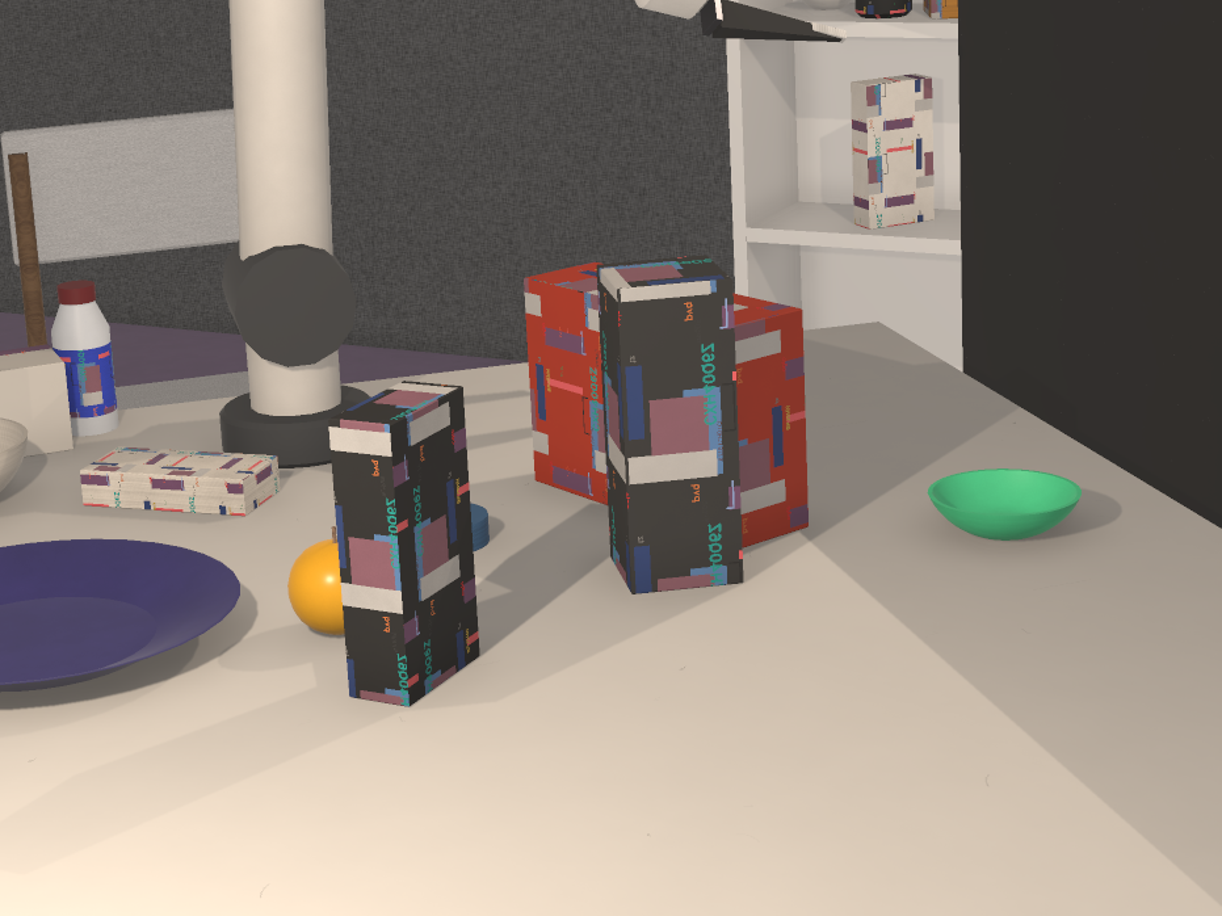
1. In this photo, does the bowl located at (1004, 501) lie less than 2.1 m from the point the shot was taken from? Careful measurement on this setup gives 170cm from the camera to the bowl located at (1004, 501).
yep
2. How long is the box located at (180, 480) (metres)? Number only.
0.14
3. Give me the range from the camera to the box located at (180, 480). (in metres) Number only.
1.81
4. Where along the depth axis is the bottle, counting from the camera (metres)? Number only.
2.01
